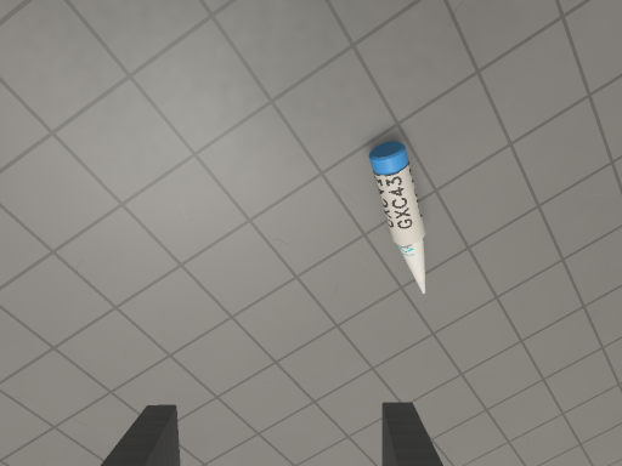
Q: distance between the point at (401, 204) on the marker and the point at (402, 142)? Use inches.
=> Looks like 1.2 inches.
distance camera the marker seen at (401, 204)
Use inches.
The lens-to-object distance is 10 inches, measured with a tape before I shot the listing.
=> 10 inches, as you mentioned.
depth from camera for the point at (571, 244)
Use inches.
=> 11.9 inches from the camera.
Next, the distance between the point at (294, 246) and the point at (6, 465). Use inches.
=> Straight line: 8.9 inches.
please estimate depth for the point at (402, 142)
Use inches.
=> The camera is 10.1 inches from the point at (402, 142).
